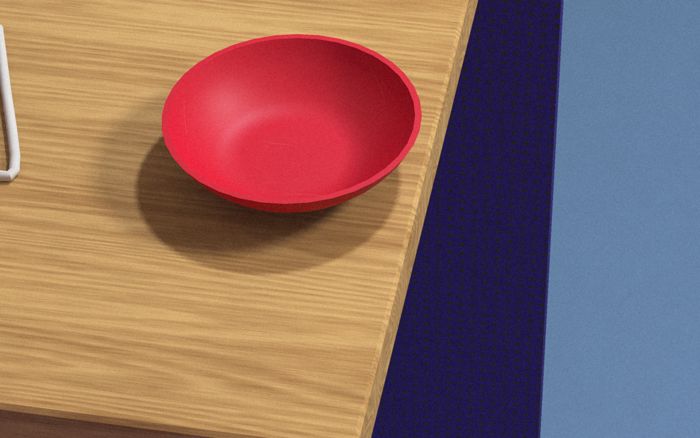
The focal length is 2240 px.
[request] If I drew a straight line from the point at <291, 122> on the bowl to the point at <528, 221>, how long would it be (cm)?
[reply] 73.8cm
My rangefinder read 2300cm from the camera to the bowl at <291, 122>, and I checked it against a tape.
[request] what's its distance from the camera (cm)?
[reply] I think there's been a mix-up: it looks like 104.3cm, not 2300cm.
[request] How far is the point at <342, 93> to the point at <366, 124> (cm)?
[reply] 2.2cm
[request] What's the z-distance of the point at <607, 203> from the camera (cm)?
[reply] 222.3cm
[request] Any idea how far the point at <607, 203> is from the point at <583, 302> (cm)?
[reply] 14.1cm
